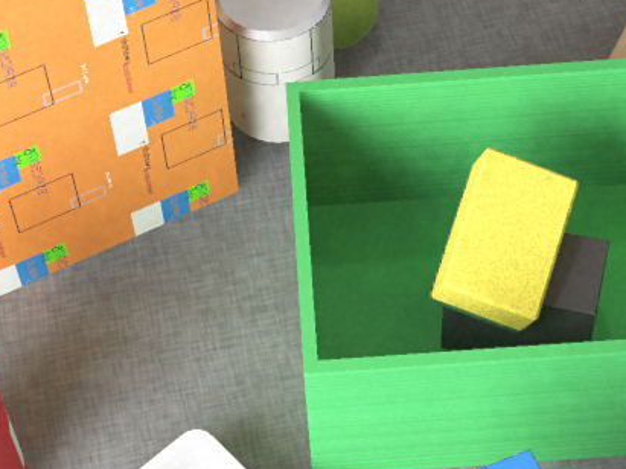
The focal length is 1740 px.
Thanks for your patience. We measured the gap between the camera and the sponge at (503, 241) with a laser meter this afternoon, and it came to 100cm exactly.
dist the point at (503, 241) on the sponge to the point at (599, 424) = 12cm
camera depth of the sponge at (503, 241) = 100cm
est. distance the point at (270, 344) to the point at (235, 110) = 17.4cm
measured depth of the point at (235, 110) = 117.5cm
